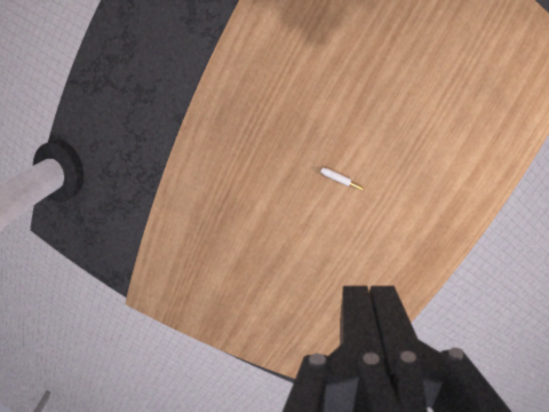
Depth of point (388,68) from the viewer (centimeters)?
approximately 35 centimetres

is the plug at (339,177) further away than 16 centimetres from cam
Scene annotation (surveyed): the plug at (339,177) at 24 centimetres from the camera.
yes

